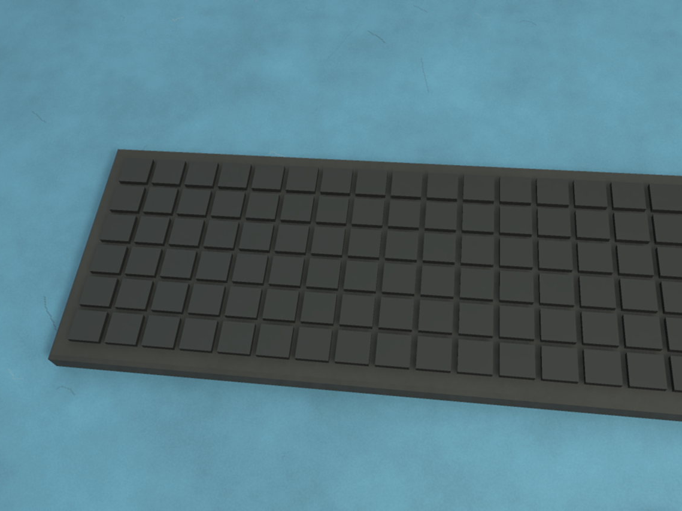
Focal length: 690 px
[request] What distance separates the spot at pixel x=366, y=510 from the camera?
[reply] 305 millimeters.
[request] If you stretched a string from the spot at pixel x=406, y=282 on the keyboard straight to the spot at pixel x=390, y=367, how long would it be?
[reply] 44 millimeters.
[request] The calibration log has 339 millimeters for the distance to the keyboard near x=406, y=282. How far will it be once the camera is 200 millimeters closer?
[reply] 139 millimeters.
